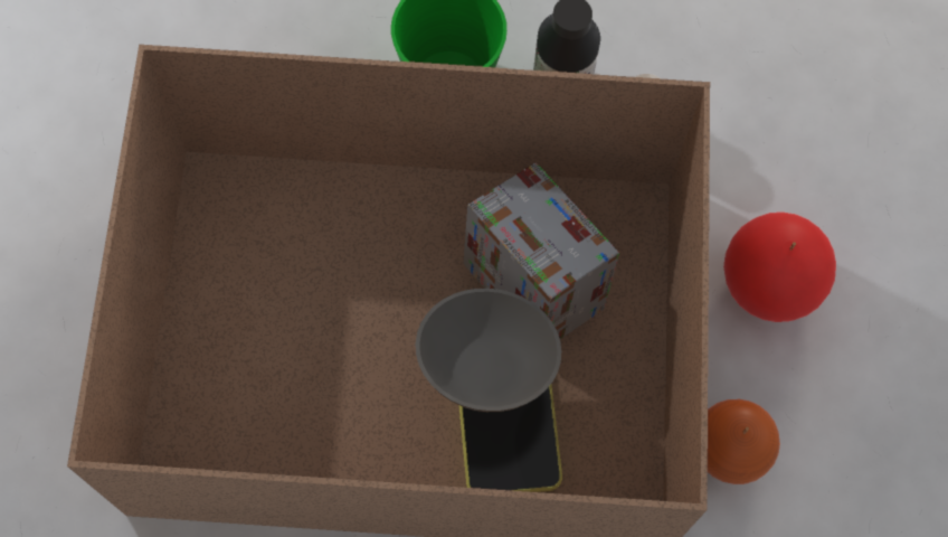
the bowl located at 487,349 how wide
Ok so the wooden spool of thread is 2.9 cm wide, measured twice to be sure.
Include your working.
Depth ≈ 98.6 cm
Edges: (416, 350), (560, 350)
Size in pixels = 560 − 416 = 144 px
Focal length ≈ 1390 px
Real size = depth × size in pixels ÷ focal length = 98.6 × 144 ÷ 1390 = 10.2 cm
